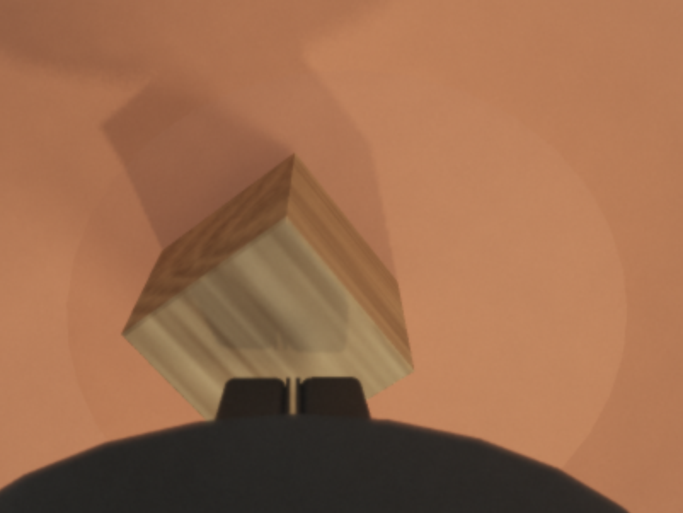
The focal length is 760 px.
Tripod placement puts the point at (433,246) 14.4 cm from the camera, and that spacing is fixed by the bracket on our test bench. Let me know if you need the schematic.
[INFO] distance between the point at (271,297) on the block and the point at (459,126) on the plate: 4.8 cm
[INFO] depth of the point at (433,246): 14.4 cm
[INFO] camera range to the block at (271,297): 11.2 cm
